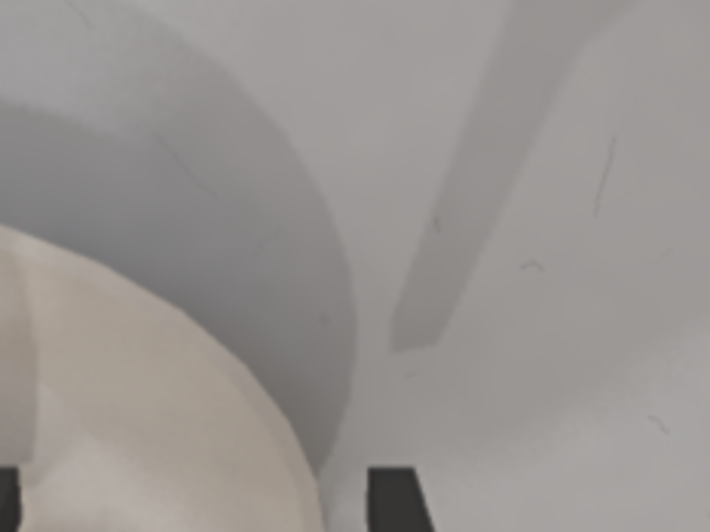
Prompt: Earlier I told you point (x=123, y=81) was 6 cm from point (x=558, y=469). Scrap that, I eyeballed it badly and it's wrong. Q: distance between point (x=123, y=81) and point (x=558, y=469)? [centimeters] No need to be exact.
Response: around 11 cm

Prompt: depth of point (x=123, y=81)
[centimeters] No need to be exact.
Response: around 13 cm

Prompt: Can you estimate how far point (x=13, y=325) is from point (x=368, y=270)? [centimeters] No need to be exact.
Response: around 5 cm

